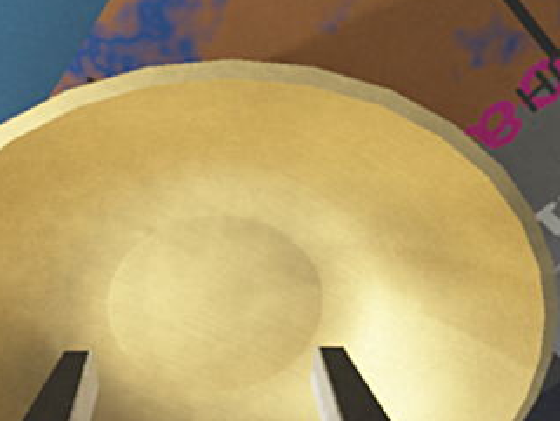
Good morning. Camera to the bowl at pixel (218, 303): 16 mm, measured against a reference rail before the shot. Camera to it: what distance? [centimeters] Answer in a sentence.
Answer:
I think there's been a mix-up: it looks like 16.1 cm, not 16 mm.
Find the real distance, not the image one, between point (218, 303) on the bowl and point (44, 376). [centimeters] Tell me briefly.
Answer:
That's roughly 6 cm.
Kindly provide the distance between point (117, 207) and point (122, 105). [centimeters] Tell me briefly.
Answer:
~4.7 cm
